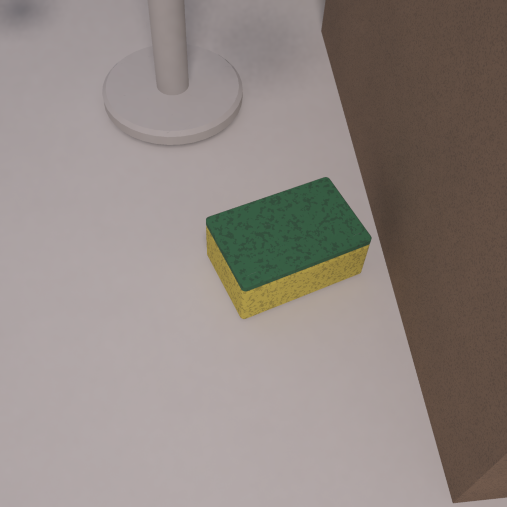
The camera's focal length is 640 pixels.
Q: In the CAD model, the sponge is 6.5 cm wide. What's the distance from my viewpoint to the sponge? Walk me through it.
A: Actual span = 6.5 cm, as given
Endpoints: (269, 195), (308, 293)
Span in pixels = √((308 − 269)² + (293 − 195)²) = 105 px
Depth = focal length × actual span ÷ span in pixels = 640 × 6.5 ÷ 105 = 39.6 cm
